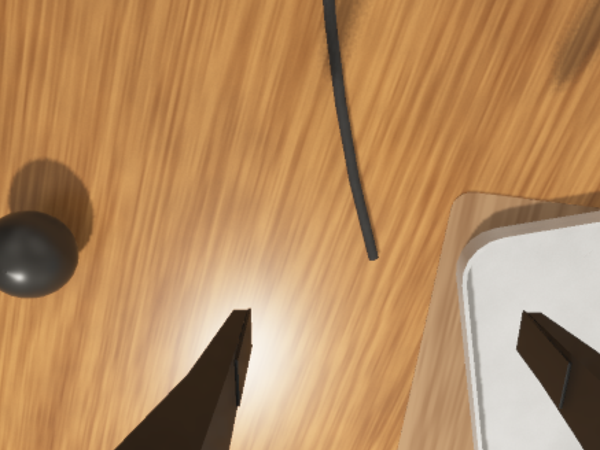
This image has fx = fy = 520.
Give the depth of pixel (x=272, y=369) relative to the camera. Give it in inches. 11.6
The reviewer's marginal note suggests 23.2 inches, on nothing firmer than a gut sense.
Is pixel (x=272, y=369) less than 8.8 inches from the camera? No
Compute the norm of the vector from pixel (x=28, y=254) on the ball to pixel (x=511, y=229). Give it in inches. 8.9
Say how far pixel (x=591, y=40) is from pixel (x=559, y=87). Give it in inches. 0.9
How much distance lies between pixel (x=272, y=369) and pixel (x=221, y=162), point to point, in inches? 4.8
